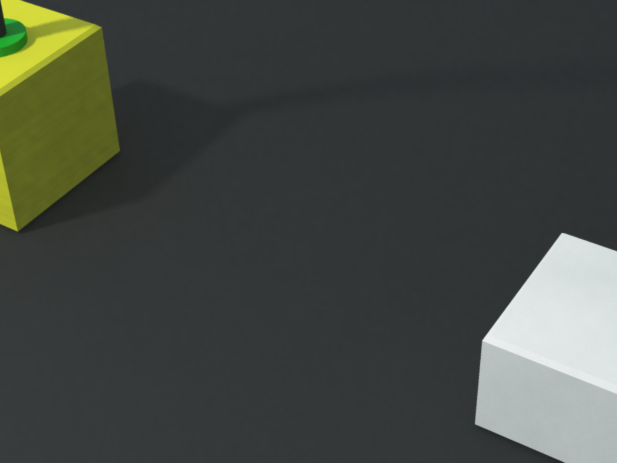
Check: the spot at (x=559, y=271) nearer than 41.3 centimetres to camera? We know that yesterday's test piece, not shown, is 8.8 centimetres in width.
No
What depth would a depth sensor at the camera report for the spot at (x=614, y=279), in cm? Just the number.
49.6
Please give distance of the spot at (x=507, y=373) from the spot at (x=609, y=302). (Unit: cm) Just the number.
5
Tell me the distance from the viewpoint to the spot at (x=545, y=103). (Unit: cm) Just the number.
68.8
